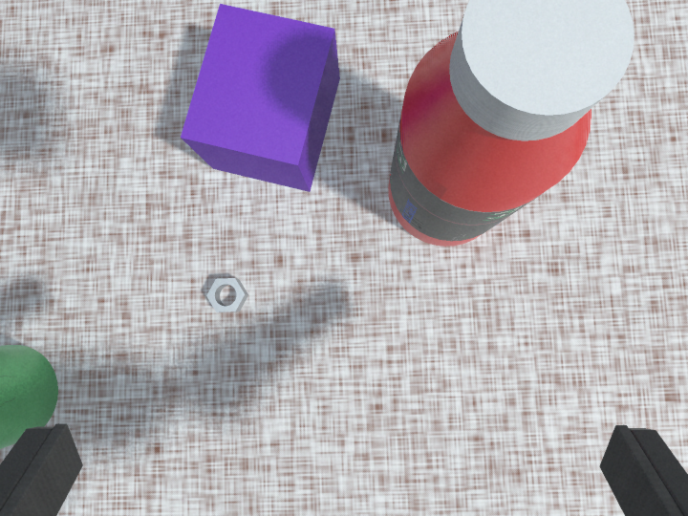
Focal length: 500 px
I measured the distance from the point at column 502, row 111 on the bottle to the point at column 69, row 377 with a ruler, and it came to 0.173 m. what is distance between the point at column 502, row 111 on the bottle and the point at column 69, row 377 0.173 m
